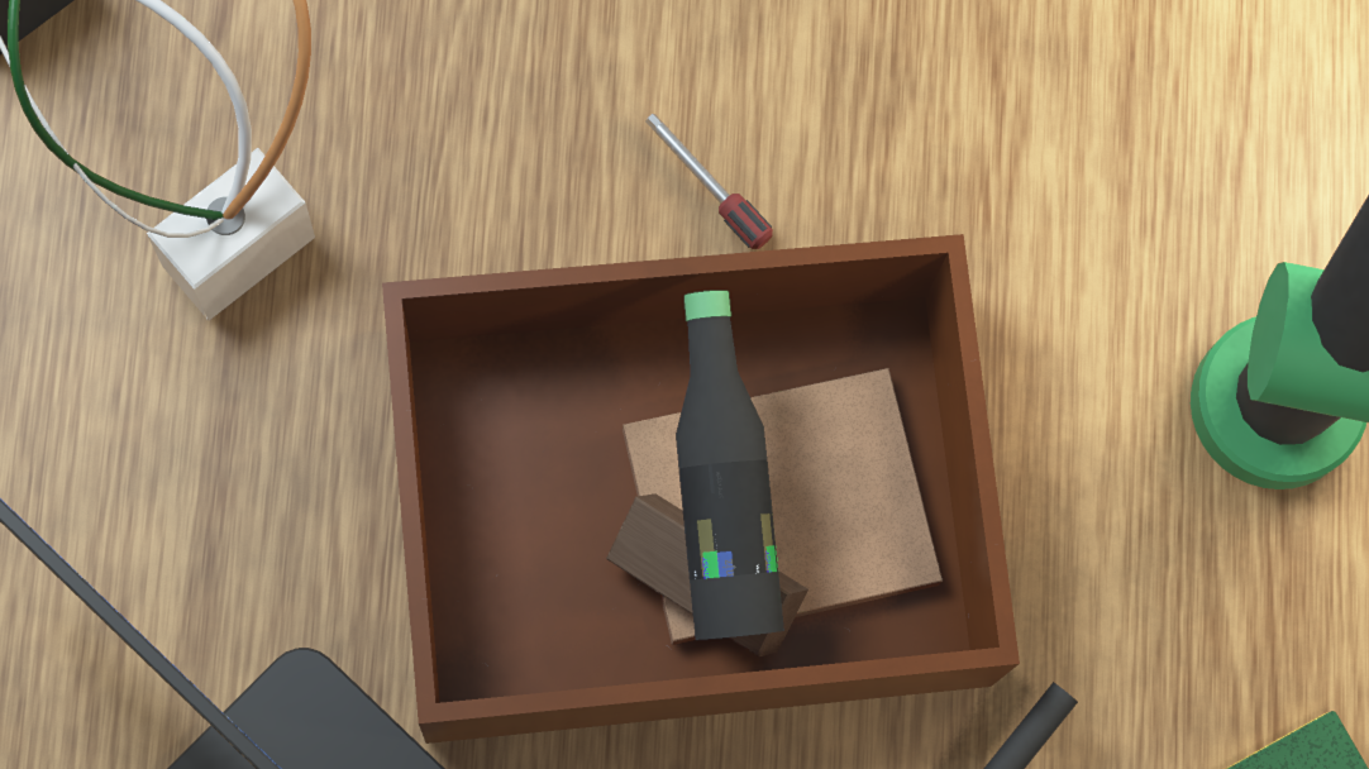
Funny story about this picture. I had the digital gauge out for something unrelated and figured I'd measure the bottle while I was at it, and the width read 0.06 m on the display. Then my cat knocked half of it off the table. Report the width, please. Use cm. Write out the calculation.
Real size = 6.0 cm (given)
Answer: 6.0 cm
